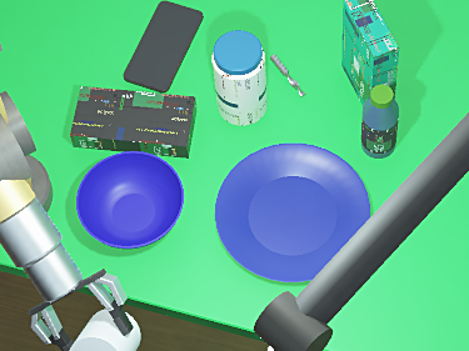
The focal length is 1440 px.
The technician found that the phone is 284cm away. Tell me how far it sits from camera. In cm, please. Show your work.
Distance = 284.0 cm (from the question)
There's nothing to calculate: the depth is 284.0 cm.
